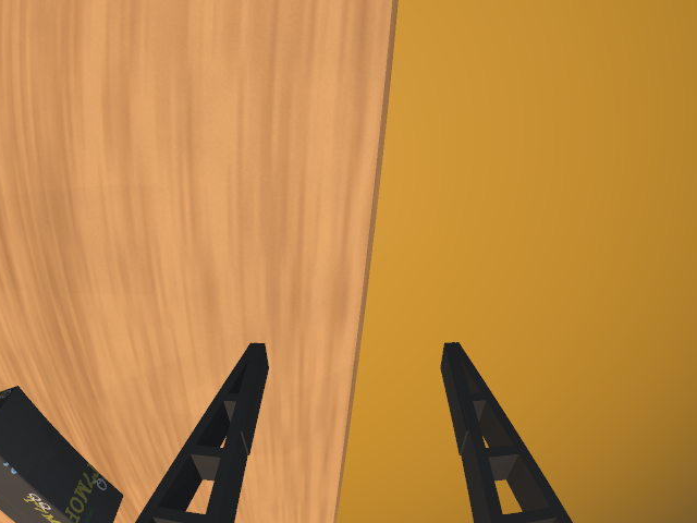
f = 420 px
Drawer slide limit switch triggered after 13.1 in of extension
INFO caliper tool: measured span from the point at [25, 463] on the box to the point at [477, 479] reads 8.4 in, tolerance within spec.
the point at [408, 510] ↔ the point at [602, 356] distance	43 in.
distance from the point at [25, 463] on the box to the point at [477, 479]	8.4 in.
